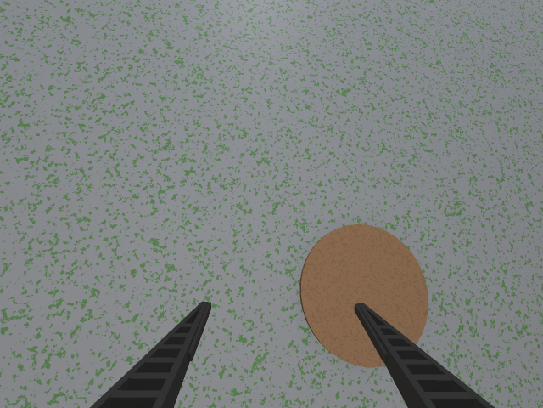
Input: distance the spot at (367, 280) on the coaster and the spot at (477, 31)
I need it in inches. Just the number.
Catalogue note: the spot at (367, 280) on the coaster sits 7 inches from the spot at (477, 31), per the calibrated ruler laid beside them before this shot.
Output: 7
